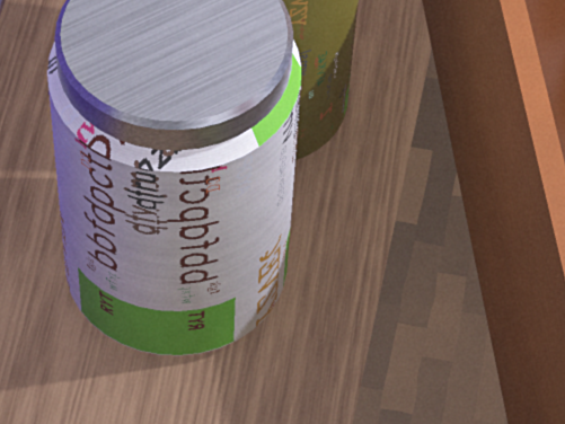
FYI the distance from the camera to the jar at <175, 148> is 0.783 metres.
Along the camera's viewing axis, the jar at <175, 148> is 0.783 metres out.
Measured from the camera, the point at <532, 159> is 0.811 metres away.
